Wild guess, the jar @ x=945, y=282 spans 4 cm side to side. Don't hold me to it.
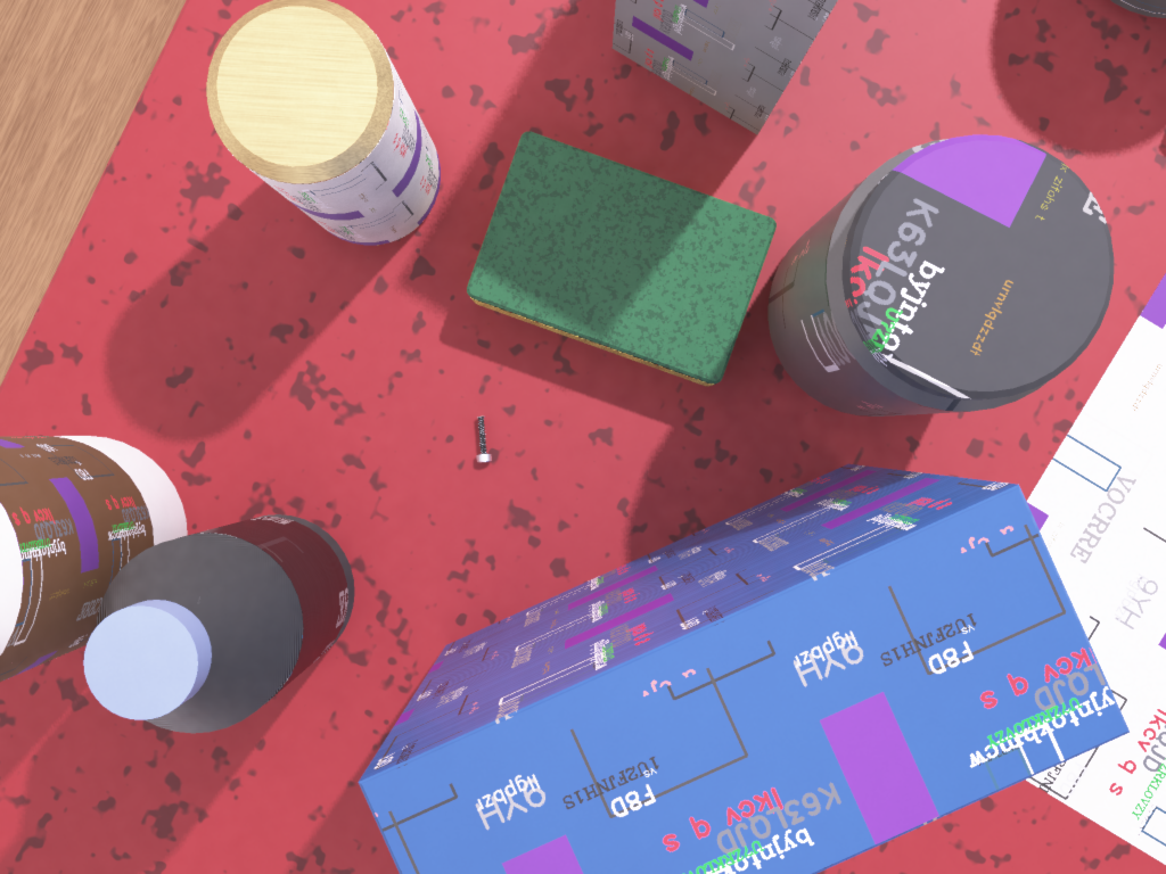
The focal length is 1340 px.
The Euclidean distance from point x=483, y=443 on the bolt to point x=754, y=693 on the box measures 22 cm.
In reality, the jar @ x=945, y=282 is 8 cm wide.
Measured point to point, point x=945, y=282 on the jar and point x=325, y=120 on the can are 18 cm apart.
